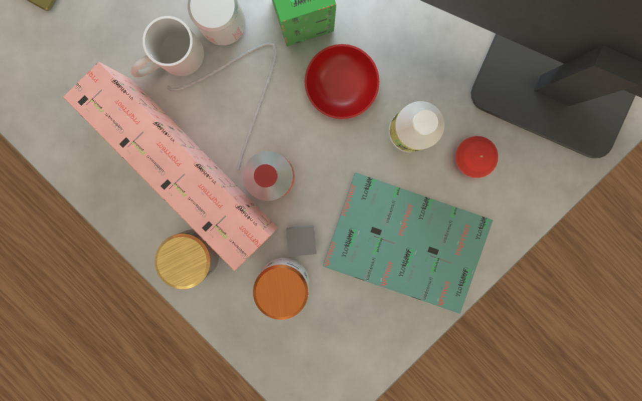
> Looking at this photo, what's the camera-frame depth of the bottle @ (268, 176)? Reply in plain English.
I'd say 1.087 m.
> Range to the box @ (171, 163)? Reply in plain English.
Looks like 1.049 m.
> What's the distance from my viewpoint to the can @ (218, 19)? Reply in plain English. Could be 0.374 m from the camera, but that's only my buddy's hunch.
The depth is 1.109 m.
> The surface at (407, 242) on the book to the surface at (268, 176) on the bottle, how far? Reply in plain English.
0.252 m
